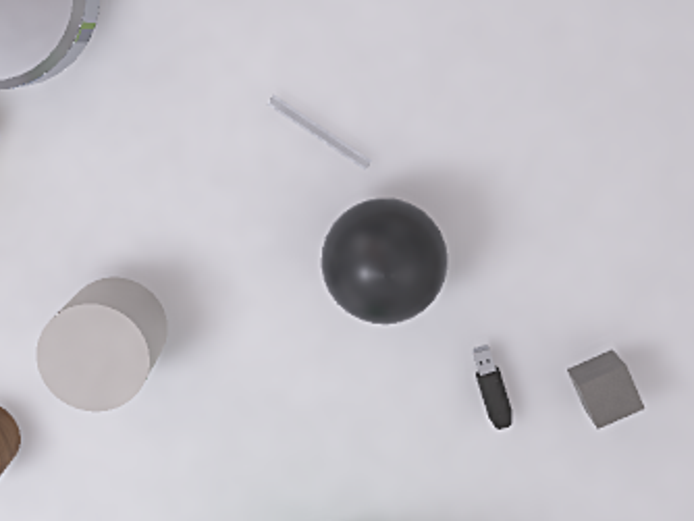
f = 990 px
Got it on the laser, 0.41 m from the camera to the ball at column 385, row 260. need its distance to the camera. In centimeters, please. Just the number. 41
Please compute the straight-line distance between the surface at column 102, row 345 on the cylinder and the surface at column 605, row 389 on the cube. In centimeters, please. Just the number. 22.9
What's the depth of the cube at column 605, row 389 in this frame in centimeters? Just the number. 45.7
